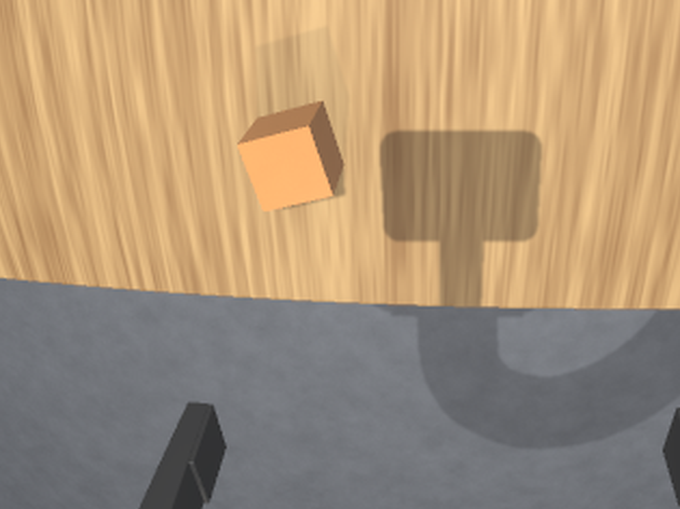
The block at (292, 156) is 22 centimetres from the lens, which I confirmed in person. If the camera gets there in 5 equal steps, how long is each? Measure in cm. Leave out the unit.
4.4
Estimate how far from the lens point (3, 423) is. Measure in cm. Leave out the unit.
157.4
